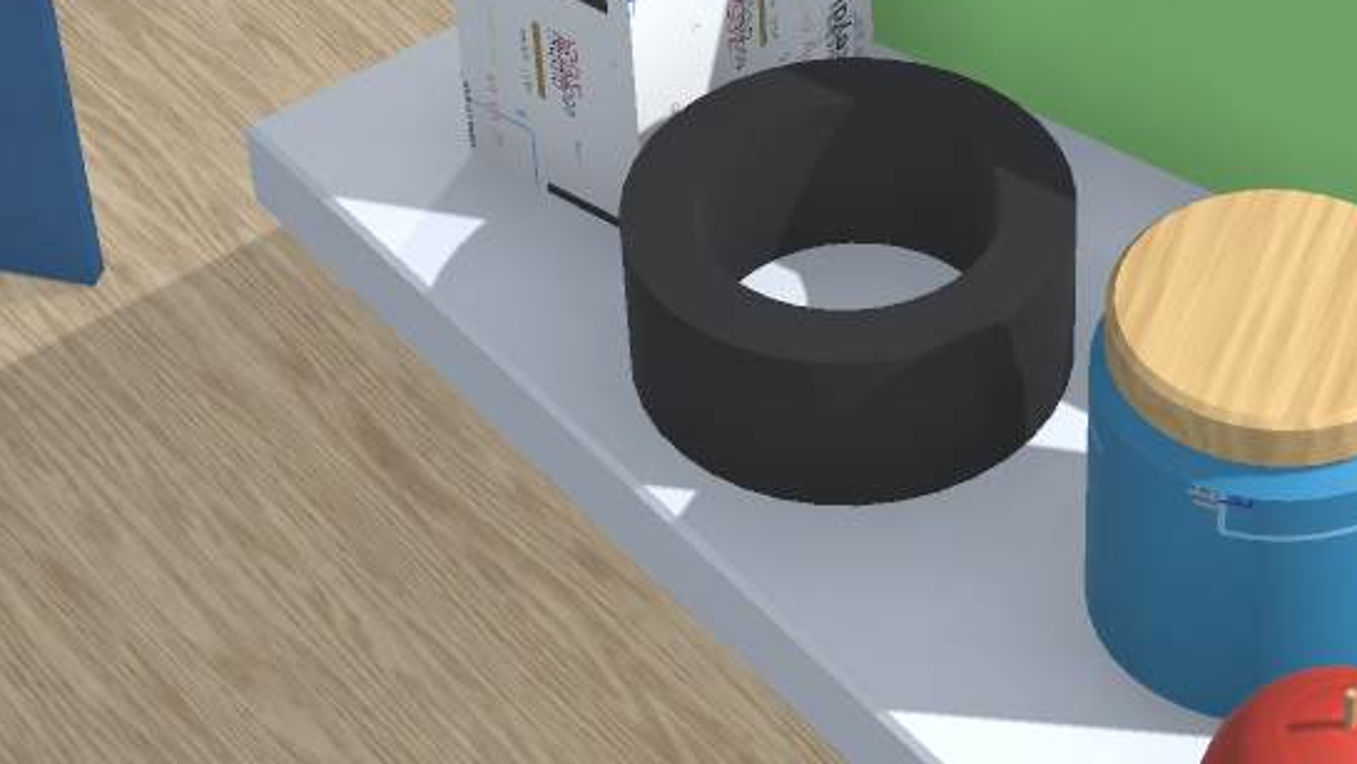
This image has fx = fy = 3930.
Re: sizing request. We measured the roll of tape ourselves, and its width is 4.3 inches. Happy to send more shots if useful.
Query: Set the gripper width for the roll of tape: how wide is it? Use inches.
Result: 4.3
